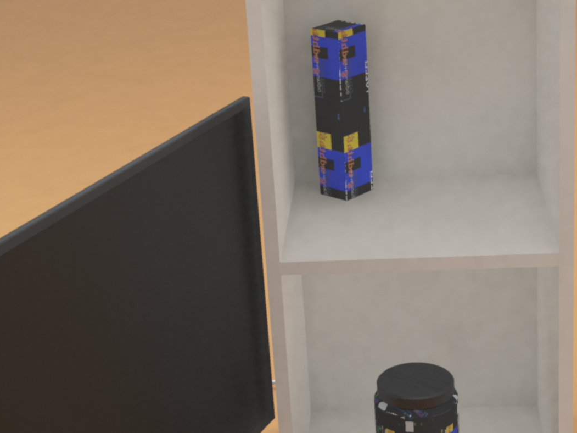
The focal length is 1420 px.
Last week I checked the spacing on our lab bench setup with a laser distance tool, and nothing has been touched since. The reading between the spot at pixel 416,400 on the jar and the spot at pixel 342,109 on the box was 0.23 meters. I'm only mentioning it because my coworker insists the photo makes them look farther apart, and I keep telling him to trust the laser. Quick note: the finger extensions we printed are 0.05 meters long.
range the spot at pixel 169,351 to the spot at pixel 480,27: 0.38 meters
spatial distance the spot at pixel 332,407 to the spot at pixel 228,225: 0.32 meters
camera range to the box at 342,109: 1.1 meters
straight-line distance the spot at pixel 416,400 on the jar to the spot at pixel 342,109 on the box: 0.23 meters
